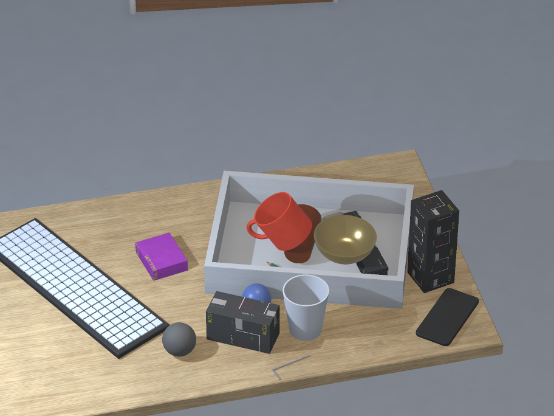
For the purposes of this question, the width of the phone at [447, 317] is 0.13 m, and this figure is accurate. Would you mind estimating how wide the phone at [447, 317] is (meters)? 0.13 m.
